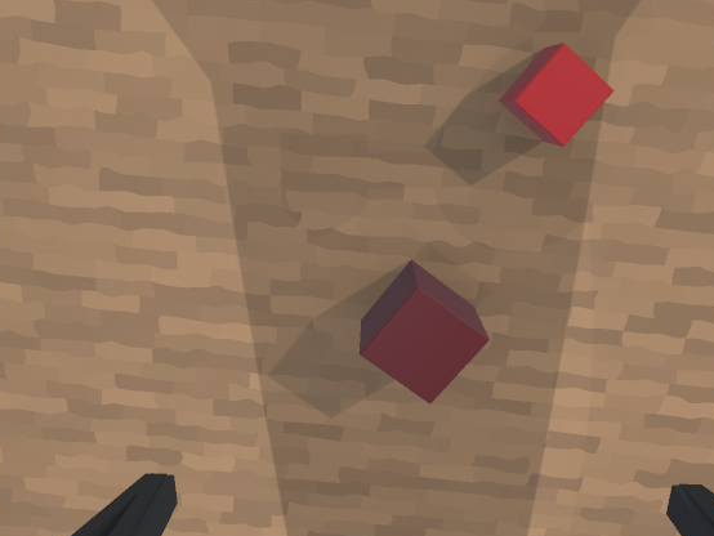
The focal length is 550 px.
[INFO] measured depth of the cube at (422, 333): 8.6 in.
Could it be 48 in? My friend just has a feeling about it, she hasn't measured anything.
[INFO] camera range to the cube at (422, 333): 8.6 in.
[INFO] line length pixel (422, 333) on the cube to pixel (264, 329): 3.2 in.
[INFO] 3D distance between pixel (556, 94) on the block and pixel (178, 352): 7.9 in.
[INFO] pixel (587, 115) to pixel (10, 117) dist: 9.2 in.
